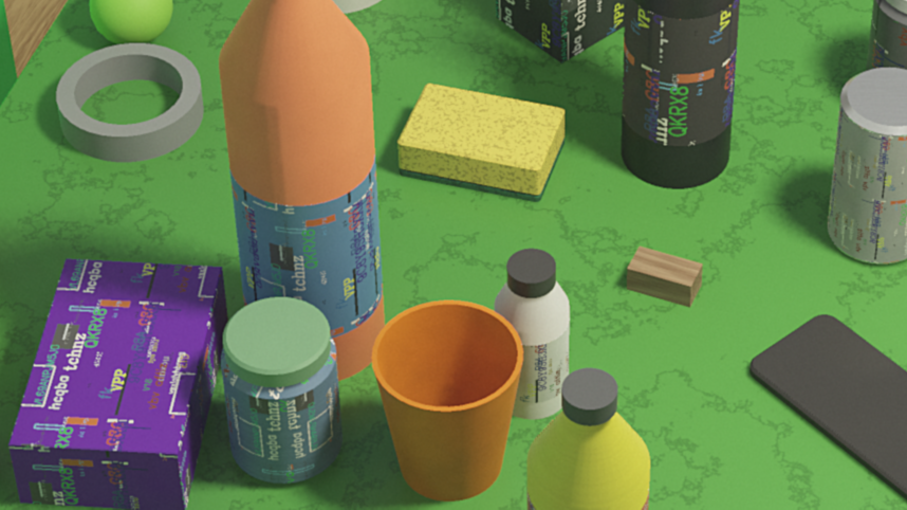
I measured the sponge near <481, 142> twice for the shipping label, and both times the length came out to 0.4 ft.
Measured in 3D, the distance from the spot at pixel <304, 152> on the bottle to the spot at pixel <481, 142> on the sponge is 1 ft.
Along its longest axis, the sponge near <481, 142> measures 0.4 ft.
